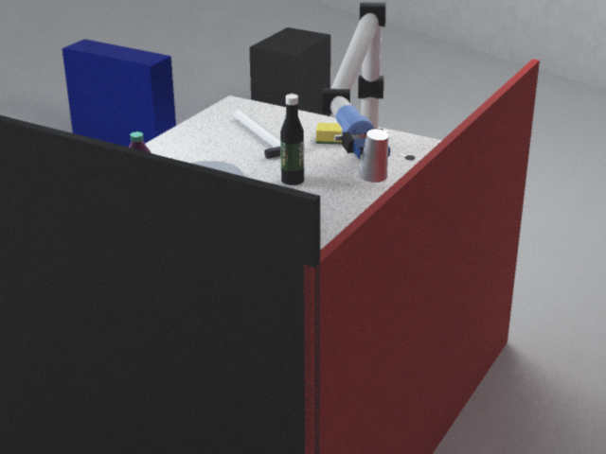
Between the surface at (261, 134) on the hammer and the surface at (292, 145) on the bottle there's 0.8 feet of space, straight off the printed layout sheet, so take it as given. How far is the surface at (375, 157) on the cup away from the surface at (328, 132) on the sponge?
Roughly 1.5 feet.
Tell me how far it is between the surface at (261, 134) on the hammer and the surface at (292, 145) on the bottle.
0.8 feet.
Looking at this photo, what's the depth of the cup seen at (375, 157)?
Roughly 5.6 feet.
